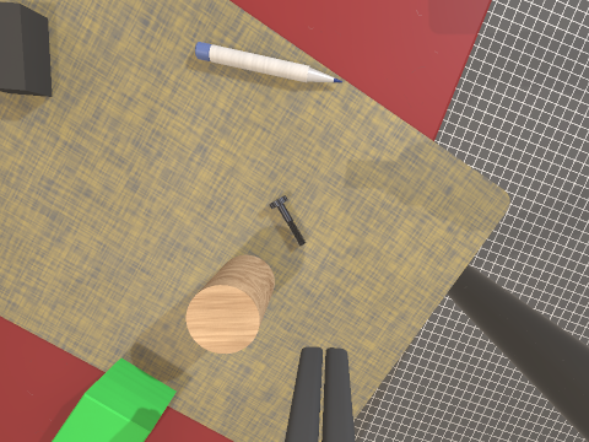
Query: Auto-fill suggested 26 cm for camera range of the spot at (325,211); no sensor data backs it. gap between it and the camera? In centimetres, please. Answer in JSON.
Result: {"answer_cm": 22.7}
